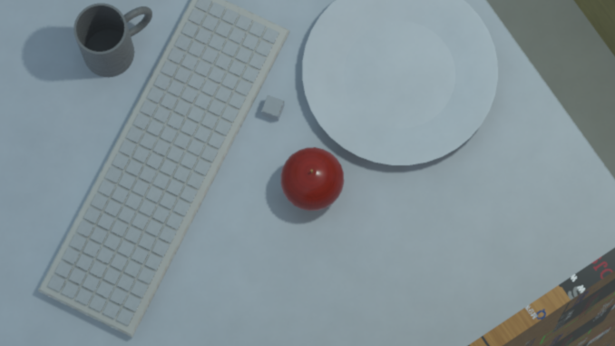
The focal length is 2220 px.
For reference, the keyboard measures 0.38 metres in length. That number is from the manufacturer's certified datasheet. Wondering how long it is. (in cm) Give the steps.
Real size ~ 38.0 cm (your figure)
There's nothing to calculate: the length is 38.0 cm.
